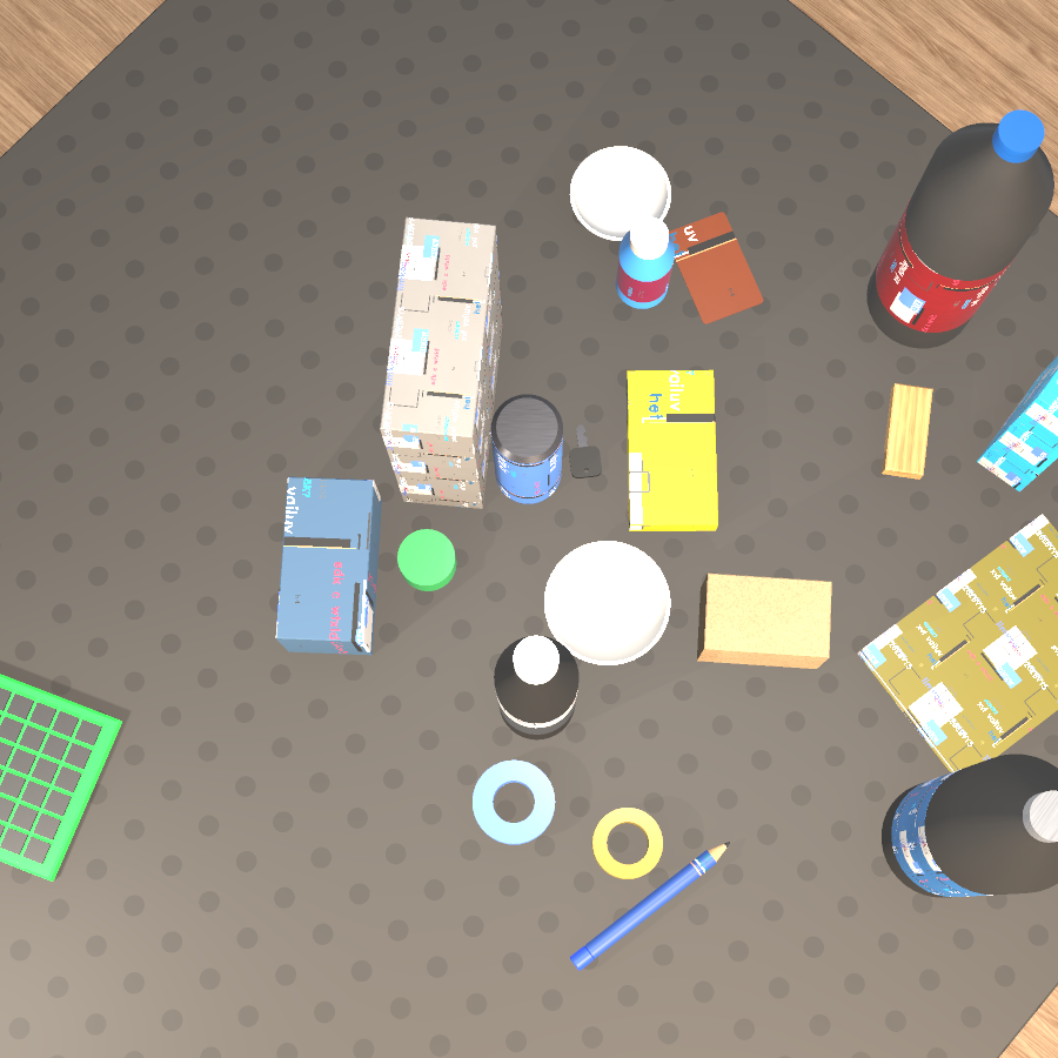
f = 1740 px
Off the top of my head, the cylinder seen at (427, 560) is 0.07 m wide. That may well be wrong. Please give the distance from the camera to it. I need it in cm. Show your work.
Real size ~ 4.5 cm
Opposite edges: (397, 560), (455, 560)
Size in pixels = 455 - 397 = 58 px
Distance = focal length * real size / size in pixels = 1740 * 4.5 / 58 = 135.0 cm
